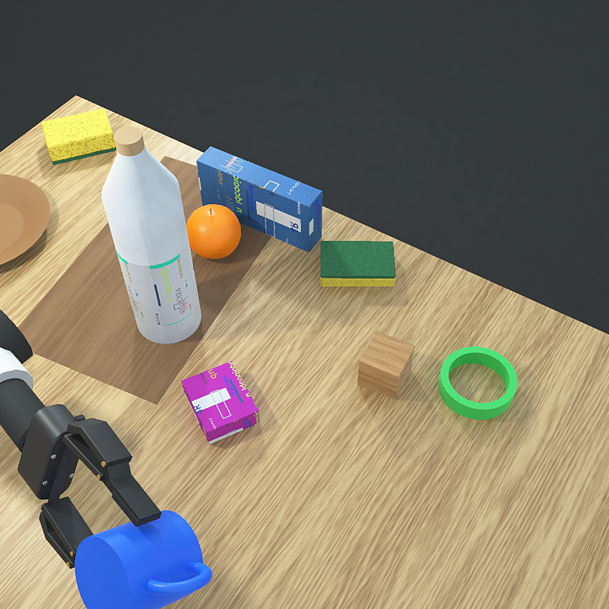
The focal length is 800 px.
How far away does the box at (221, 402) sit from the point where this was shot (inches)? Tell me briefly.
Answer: Close to 38.1 inches.
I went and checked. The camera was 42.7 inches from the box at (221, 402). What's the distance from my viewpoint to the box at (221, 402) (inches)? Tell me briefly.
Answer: That's 42.7 inches.
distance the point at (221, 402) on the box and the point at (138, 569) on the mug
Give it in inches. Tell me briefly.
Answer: 14.9 inches
